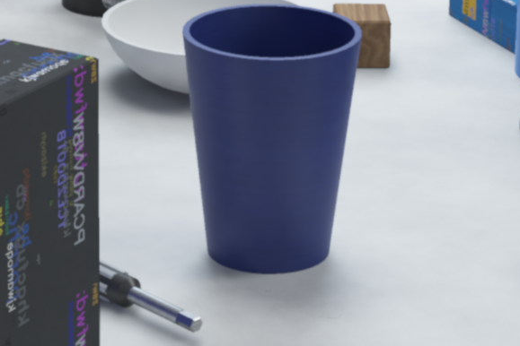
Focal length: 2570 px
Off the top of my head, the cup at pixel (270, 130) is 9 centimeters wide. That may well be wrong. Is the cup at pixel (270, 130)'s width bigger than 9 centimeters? nope
